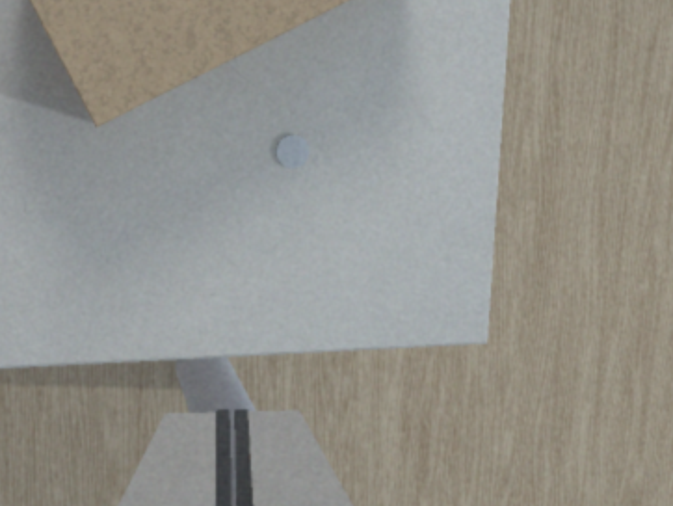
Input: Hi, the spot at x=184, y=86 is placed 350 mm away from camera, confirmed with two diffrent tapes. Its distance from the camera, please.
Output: 350 mm
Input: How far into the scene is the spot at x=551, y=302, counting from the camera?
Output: 1304 mm
